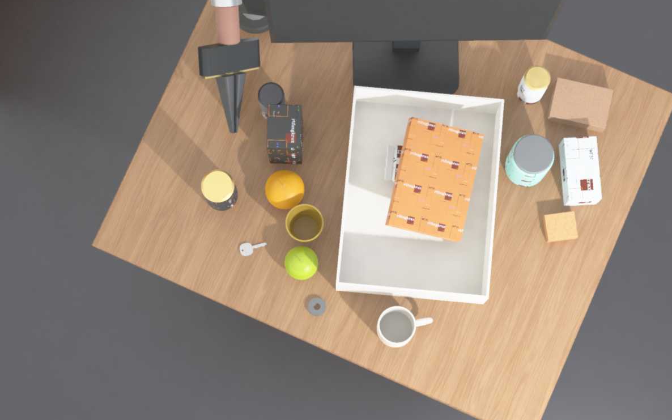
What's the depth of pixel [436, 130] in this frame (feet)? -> 10.4 feet
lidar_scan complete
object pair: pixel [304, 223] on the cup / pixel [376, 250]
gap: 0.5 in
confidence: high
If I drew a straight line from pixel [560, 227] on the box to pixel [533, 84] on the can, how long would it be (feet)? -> 1 foot
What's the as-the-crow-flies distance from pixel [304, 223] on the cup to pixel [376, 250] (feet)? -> 0.5 in can't be right. It looks like about 0.5 feet.
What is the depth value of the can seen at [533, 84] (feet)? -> 10.4 feet
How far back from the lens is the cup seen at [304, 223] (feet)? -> 10.7 feet
